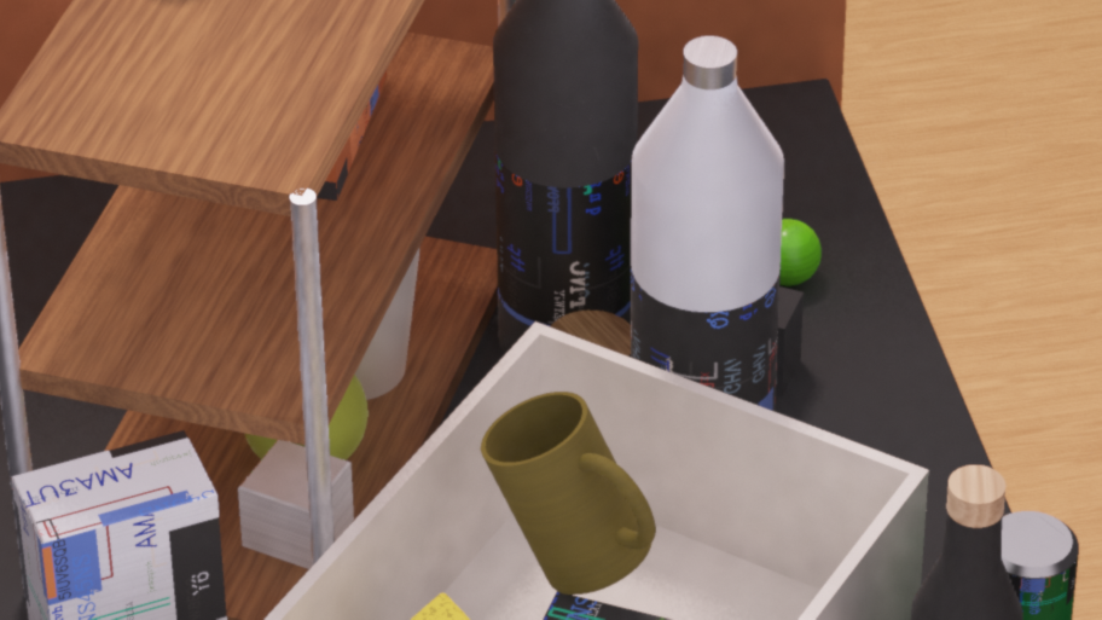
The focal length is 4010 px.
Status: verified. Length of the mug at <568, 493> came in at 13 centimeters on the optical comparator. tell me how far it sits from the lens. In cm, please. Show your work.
Real size ≈ 13.0 cm (given)
Opposite edges: (524, 401), (618, 580)
Apparent size = √((618 − 524)² + (580 − 401)²) = 202 px
Depth = focal length × real size ÷ apparent size = 4010 × 13.0 ÷ 202 = 258.1 cm
